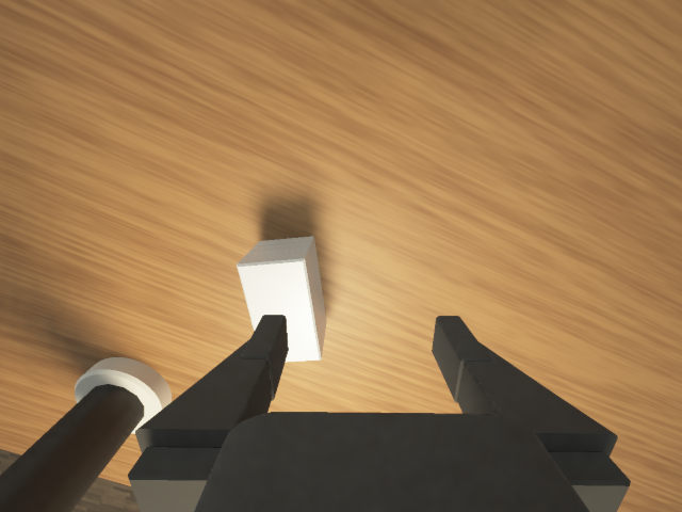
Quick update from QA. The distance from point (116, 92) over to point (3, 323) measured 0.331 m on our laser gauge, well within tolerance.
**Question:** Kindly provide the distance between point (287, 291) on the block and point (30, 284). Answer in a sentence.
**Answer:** A string stretched from point (287, 291) on the block to point (30, 284) would measure 0.324 m.

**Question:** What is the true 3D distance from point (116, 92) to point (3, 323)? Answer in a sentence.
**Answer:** Going straight from point (116, 92) to point (3, 323) covers 0.331 m.

